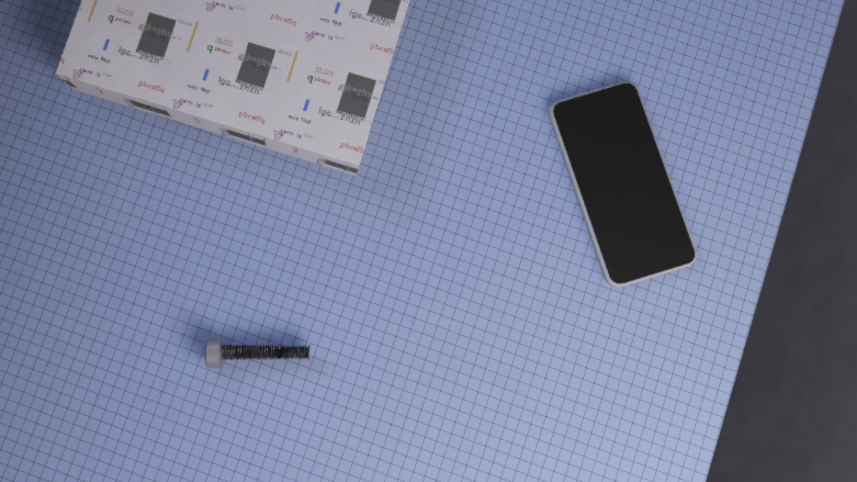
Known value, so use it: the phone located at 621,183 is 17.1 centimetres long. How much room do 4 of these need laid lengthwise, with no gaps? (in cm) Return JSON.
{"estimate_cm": 68.4}

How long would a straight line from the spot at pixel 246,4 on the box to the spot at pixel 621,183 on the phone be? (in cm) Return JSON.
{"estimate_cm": 36}

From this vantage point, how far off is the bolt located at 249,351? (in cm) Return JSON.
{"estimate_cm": 70.3}

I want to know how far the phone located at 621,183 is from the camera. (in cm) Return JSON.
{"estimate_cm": 73.2}

